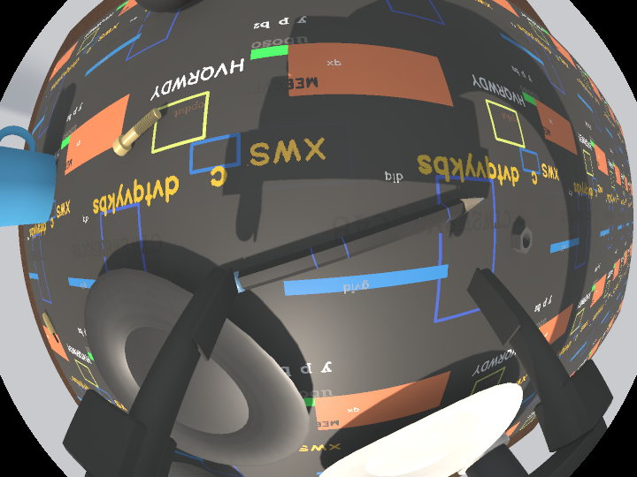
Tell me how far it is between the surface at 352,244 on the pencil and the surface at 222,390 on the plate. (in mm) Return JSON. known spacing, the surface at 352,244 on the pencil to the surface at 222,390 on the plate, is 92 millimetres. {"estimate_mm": 92}
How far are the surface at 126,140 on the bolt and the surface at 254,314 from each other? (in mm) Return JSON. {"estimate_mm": 97}
